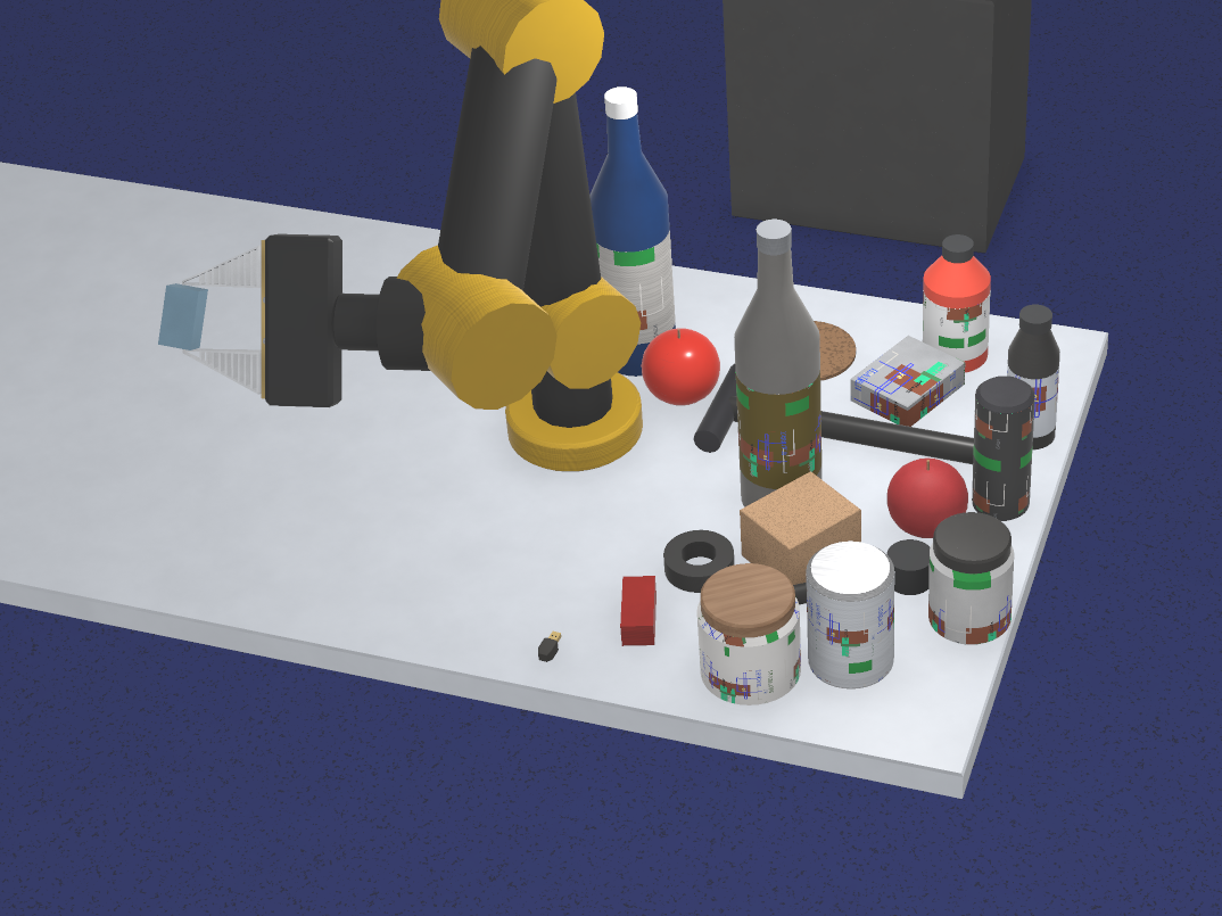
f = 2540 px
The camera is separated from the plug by 220 centimetres.
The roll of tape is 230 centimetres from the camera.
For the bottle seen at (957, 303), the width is 6 centimetres.
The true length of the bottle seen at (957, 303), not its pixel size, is 12 centimetres.
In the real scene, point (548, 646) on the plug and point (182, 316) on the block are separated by 42 centimetres, point to point.
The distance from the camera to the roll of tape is 230 centimetres.
